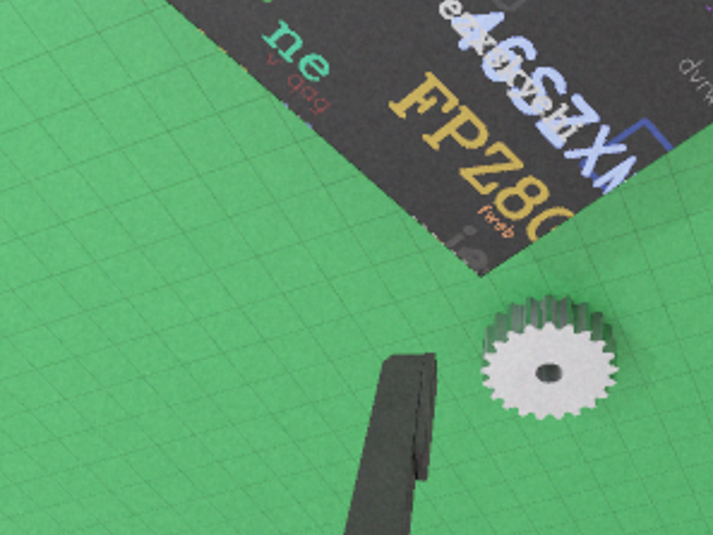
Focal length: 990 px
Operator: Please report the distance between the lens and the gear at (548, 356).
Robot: 26.6 centimetres
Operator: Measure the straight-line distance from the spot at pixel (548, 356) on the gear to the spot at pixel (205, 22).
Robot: 12.5 centimetres
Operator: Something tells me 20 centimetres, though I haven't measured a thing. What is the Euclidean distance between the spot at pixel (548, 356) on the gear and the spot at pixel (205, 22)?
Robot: 12.5 centimetres
